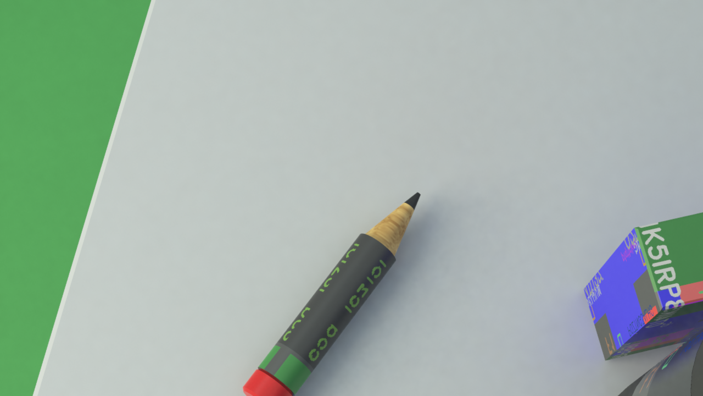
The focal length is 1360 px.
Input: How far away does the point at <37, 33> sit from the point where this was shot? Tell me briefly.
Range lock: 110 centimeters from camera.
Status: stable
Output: The z-distance from the camera to the point at <37, 33> is 110 centimeters.
